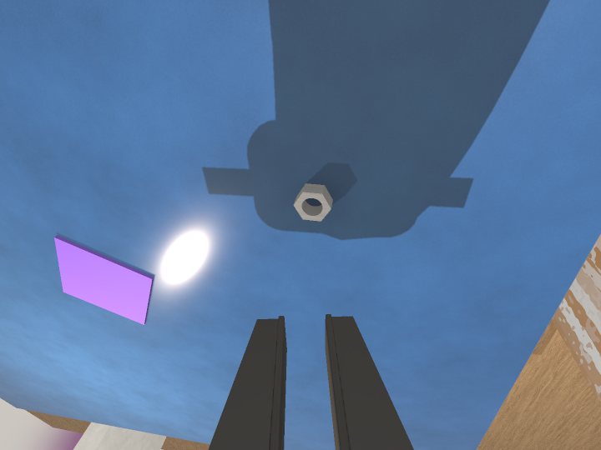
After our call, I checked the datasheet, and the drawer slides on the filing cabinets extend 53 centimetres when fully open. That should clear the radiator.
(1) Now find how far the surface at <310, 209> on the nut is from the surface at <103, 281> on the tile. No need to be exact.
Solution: Straight-line distance, the surface at <103, 281> on the tile to the surface at <310, 209> on the nut: 22 centimetres.
